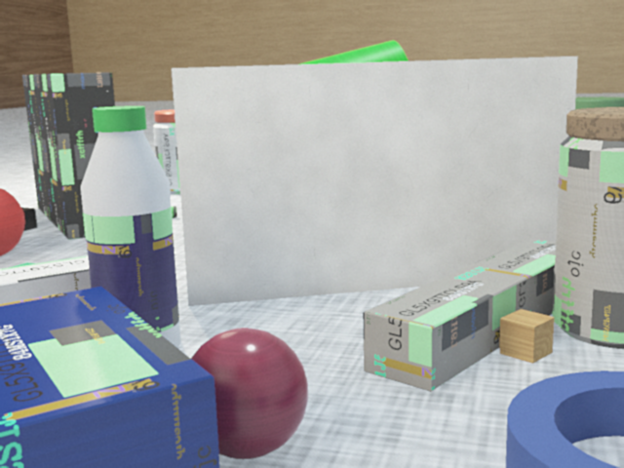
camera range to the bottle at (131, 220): 42.4 cm
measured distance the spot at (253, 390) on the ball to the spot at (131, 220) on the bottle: 16.3 cm
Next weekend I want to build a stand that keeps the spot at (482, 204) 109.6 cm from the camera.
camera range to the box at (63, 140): 74.7 cm
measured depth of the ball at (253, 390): 30.1 cm
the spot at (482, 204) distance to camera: 56.5 cm
